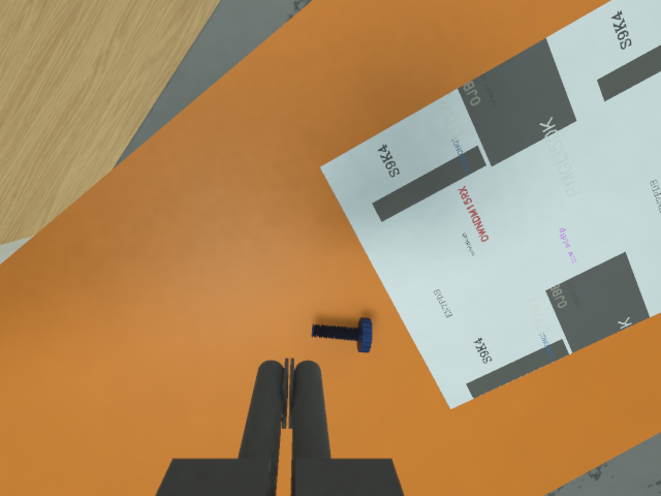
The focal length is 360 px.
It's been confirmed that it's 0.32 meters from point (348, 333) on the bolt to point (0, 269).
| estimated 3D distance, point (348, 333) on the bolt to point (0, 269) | 0.32 meters |
